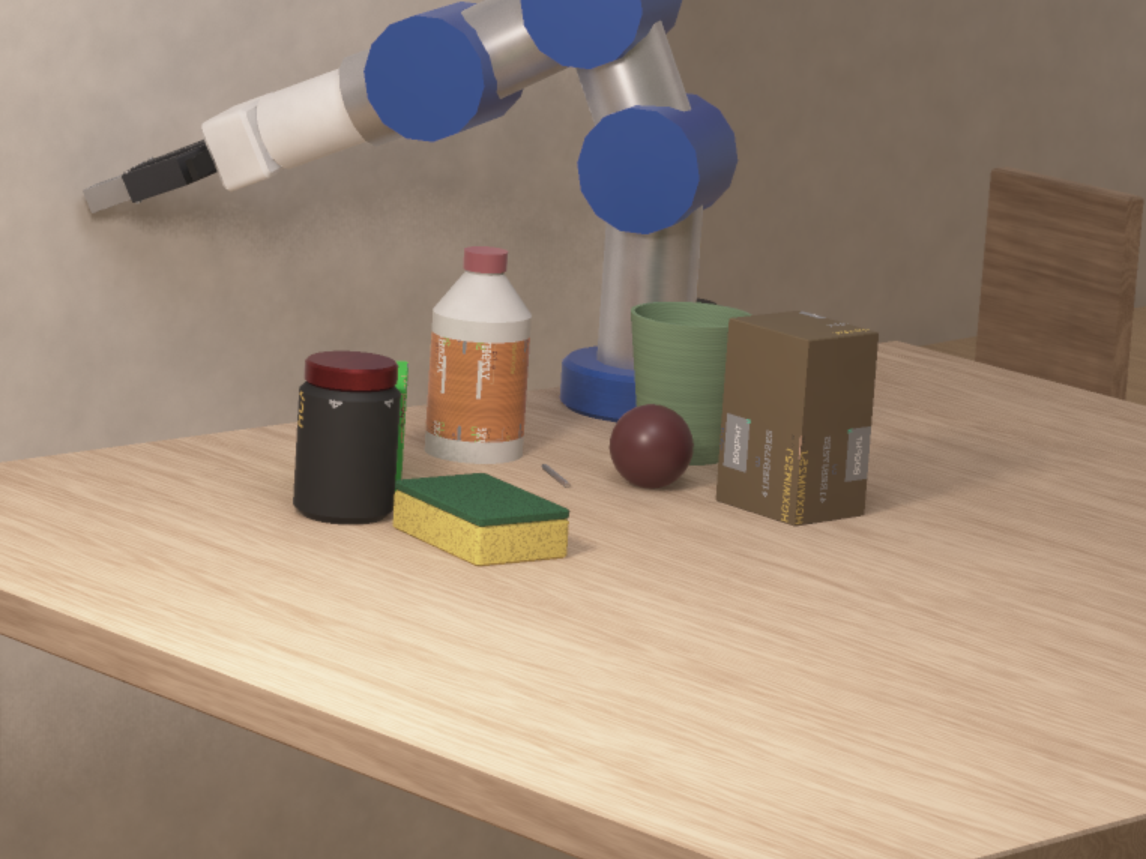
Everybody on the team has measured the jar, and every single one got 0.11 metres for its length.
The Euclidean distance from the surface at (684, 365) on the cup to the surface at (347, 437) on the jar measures 0.32 metres.
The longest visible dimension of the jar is 0.11 metres.
